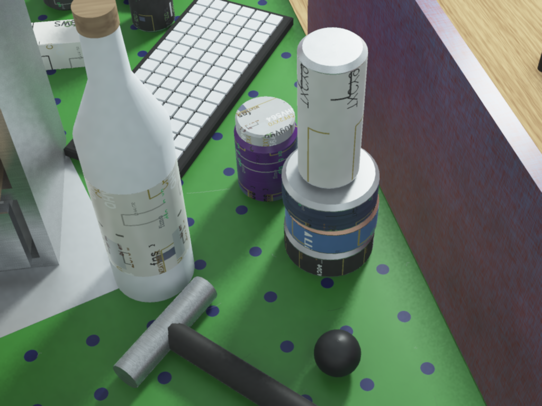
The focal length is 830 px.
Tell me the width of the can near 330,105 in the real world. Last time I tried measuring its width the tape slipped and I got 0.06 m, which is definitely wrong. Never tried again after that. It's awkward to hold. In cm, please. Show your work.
Distance ≈ 64.9 cm
Edge pixels: (297, 108), (363, 108)
Span in the image = 363 - 297 = 66 px
Actual span = distance * span in the image / focal length = 64.9 * 66 / 830 = 5.2 cm
